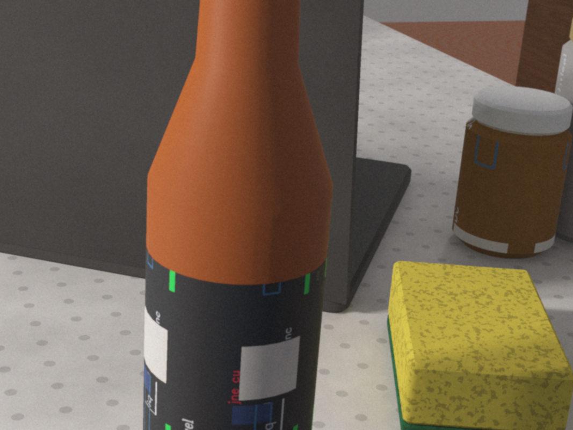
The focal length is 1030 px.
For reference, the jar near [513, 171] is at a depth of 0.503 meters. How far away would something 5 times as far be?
2.515 meters

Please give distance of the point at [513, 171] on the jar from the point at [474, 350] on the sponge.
0.156 meters

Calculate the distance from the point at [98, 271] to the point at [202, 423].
0.216 meters

